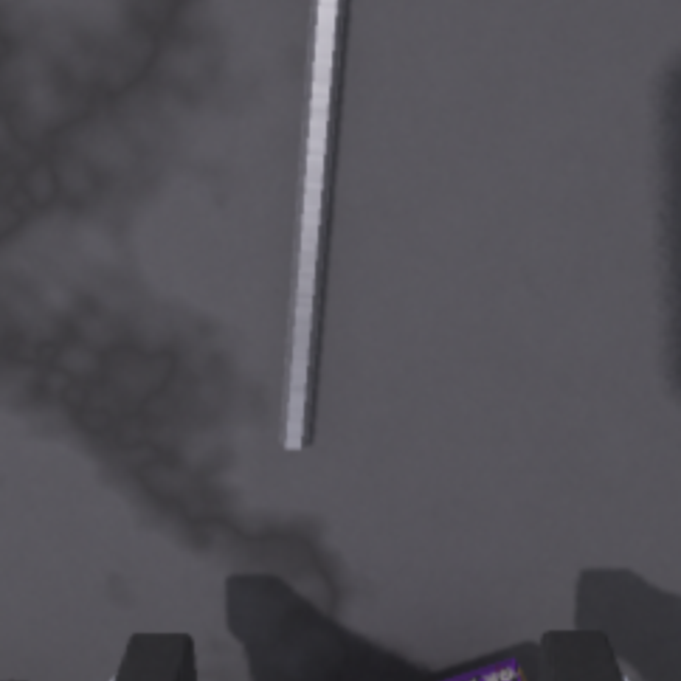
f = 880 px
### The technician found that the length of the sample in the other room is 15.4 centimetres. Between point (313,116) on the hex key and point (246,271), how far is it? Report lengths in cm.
2.6

